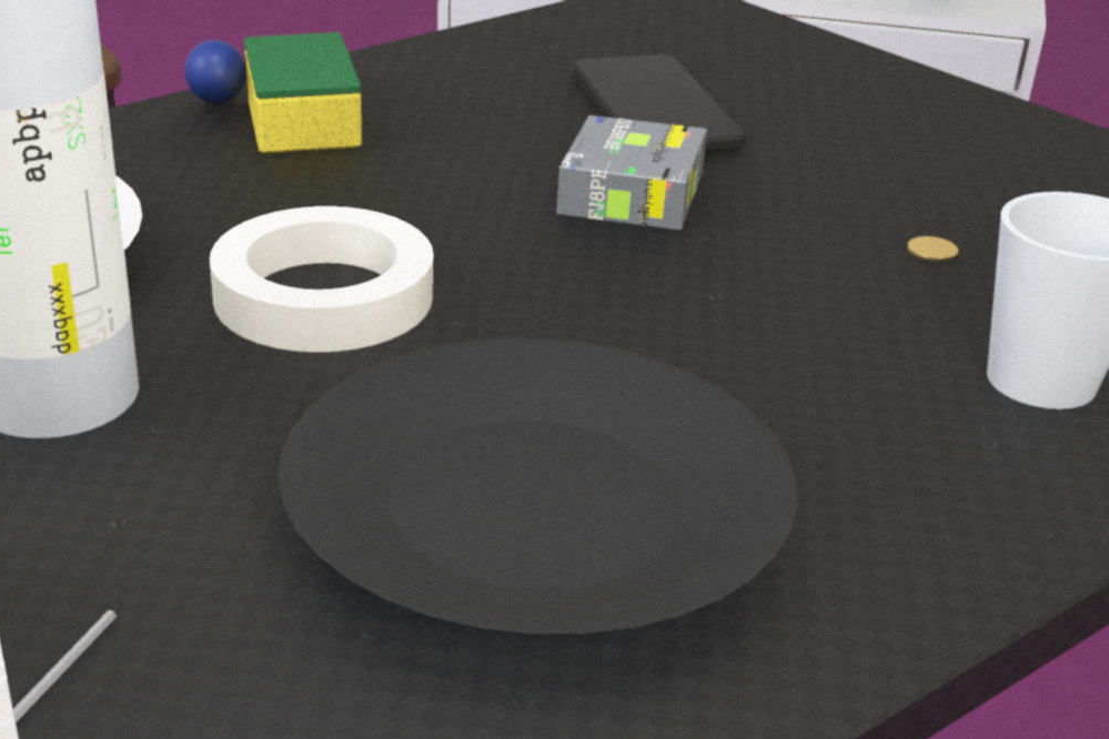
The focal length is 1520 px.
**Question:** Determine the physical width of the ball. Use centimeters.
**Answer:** 4

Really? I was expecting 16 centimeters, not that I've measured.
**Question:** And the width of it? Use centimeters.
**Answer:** 4

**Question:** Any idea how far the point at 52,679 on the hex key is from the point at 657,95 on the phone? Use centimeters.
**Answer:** 62

